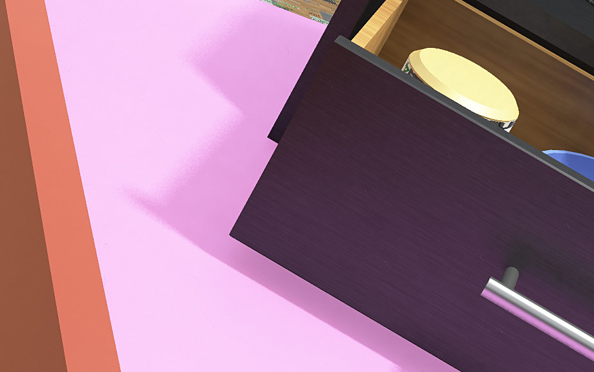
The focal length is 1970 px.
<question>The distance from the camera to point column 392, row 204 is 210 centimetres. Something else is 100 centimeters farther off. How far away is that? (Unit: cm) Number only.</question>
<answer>310</answer>
